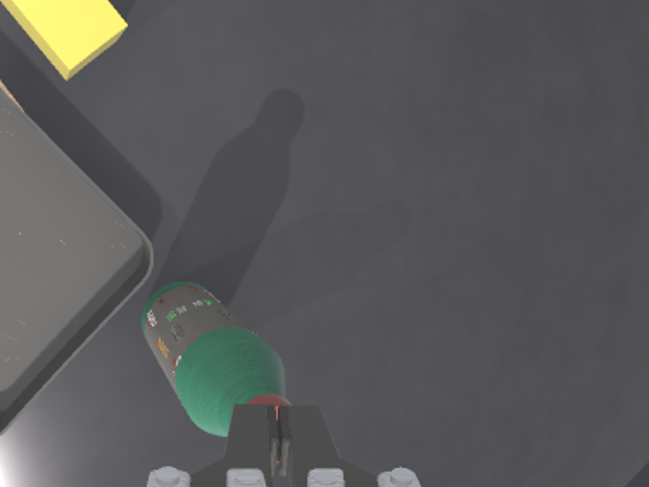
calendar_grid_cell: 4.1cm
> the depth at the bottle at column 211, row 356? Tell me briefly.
Approximately 27cm.
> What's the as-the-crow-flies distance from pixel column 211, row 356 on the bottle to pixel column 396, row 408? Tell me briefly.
Around 27.7cm, point to point.
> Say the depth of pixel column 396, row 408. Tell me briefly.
Somewhere near 50.1cm.
